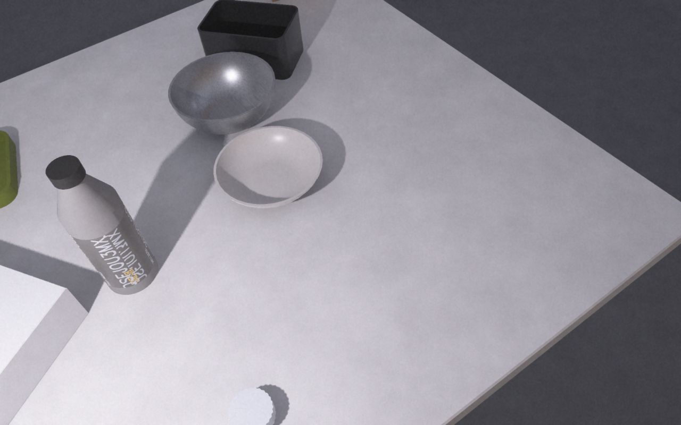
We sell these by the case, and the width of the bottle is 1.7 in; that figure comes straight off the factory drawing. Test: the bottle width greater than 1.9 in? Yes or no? no
